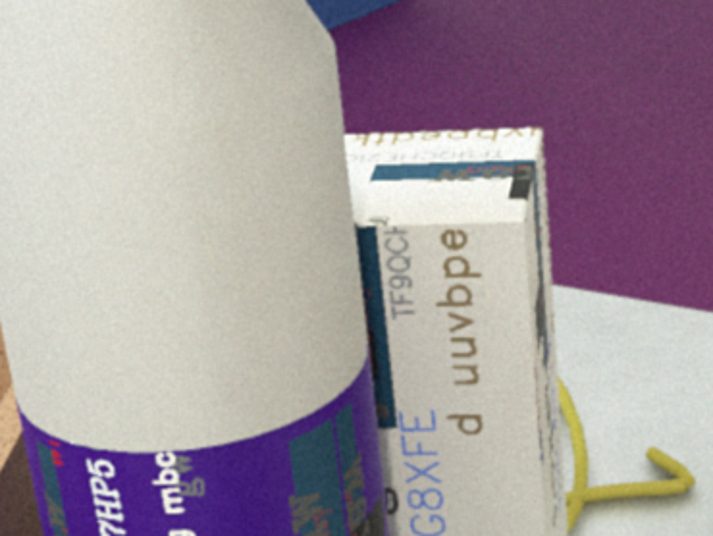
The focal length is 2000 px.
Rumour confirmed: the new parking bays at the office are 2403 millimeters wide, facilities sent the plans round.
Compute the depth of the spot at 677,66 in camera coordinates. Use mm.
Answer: 3213
